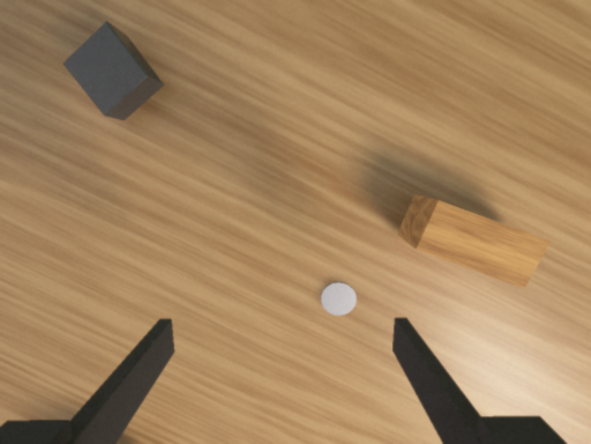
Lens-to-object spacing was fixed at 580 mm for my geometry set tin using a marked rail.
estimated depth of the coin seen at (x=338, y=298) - 194 mm
